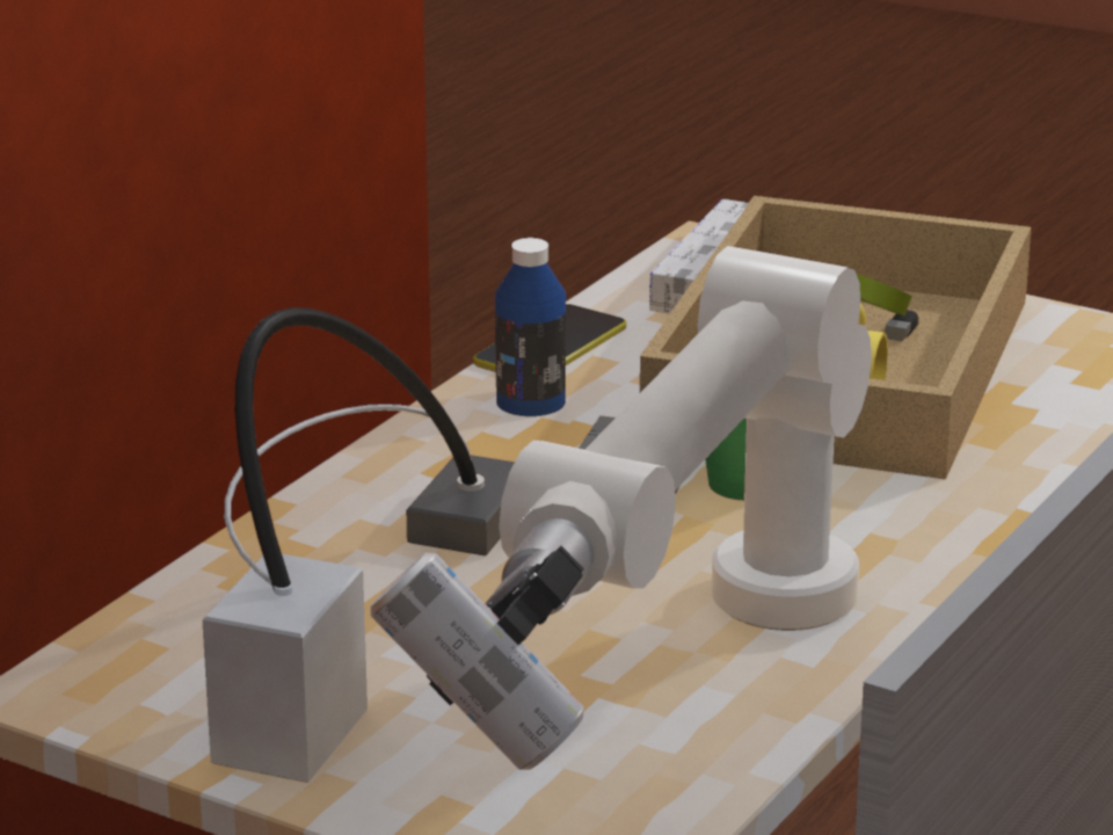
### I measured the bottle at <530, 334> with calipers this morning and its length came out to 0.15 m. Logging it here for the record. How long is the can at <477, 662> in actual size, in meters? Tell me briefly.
Along its longest axis, the can at <477, 662> measures 0.13 m.

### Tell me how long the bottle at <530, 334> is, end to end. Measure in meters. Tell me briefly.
The span of the bottle at <530, 334> along its longest direction is 0.15 m.

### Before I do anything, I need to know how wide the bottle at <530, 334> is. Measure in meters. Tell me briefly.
The width across the bottle at <530, 334> works out to 0.06 m.

